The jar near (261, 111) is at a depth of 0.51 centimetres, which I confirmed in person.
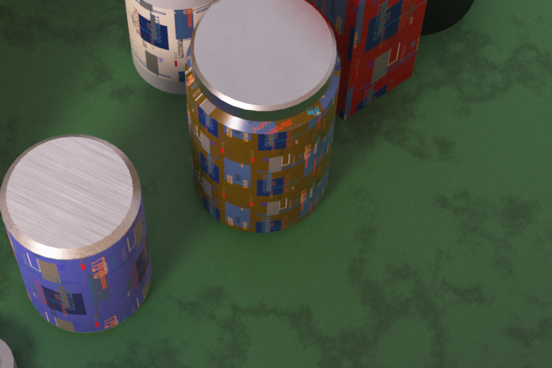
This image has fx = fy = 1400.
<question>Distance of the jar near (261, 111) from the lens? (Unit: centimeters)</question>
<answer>About 71.8 centimetres, going by the photo. Is 0.51 centimetres a typo?</answer>
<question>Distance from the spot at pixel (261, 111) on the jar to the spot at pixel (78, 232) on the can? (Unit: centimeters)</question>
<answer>About 11.3 centimetres apart.</answer>
